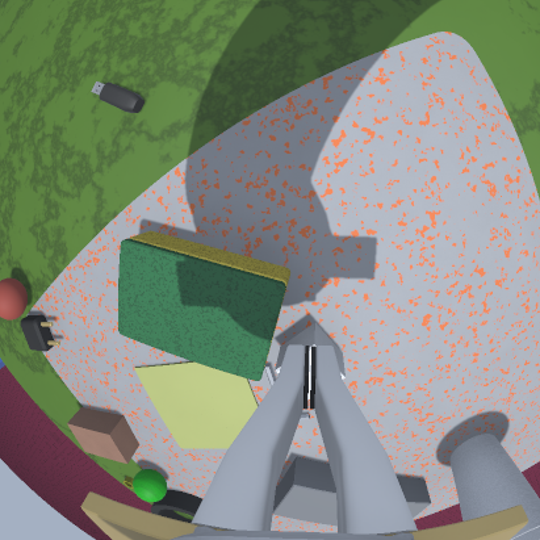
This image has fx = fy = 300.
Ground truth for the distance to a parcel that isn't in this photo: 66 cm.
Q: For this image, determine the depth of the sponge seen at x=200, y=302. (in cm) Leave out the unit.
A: 15.5
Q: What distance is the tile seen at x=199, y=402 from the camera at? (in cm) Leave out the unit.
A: 21.6
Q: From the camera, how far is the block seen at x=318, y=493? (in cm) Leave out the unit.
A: 19.1
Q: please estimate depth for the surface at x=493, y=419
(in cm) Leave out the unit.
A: 18.4
